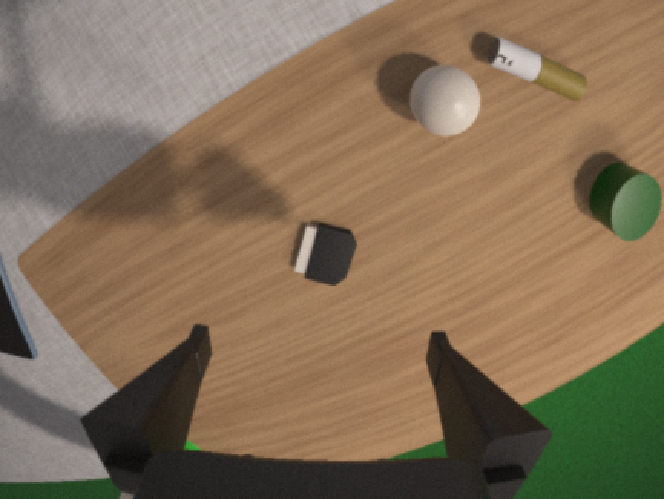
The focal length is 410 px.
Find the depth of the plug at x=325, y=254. 0.268 m
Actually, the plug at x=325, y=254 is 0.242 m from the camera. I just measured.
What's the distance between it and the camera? 0.242 m
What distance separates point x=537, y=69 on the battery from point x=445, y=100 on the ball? 0.063 m
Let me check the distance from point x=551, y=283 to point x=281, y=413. 0.228 m
